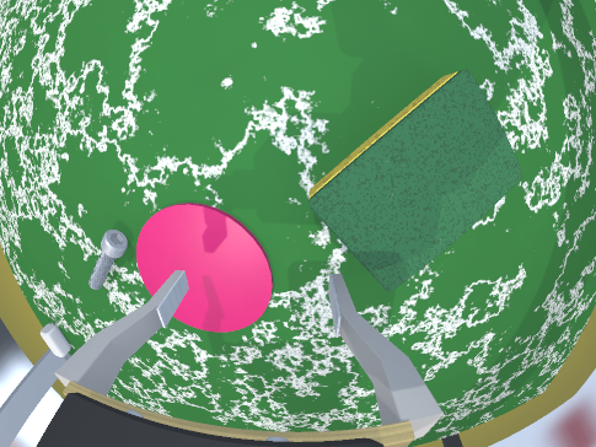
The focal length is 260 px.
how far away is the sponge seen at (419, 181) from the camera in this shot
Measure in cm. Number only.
10.5
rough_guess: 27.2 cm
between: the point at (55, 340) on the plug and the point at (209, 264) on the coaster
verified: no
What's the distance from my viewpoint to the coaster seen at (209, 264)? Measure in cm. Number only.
14.9
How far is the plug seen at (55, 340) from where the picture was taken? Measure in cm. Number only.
19.5
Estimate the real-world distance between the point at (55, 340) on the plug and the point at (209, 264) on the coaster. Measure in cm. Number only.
28.2
